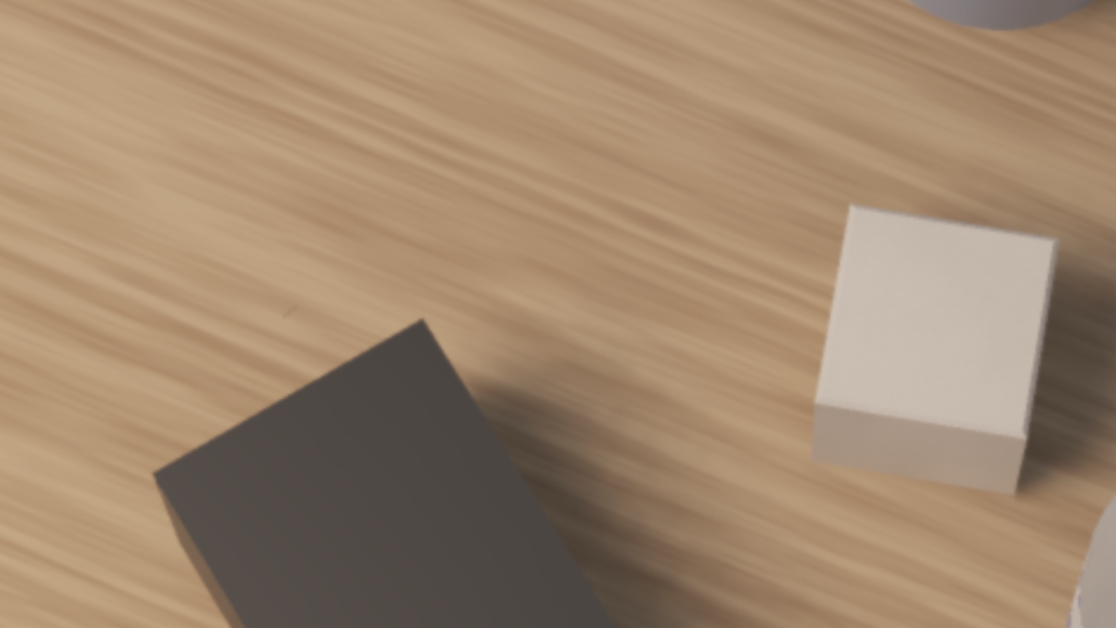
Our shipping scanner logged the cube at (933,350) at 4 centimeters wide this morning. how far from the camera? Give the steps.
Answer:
True span ≈ 4.0 cm (from the question)
Endpoints: (829, 332), (1036, 367)
Span in pixels = √((1036 − 829)² + (367 − 332)²) = 210 px
Focal length ≈ 4770 px
Distance = focal length × true span ÷ span in pixels = 4770 × 4.0 ÷ 210 = 90.9 cm
